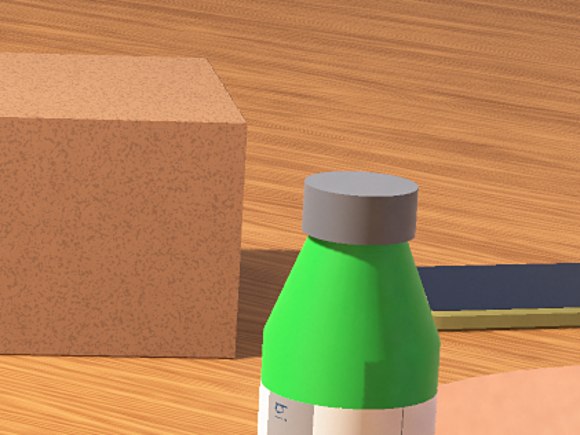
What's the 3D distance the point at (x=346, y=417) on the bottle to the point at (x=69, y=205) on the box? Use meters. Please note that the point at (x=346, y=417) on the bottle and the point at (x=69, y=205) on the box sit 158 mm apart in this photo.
0.158 m
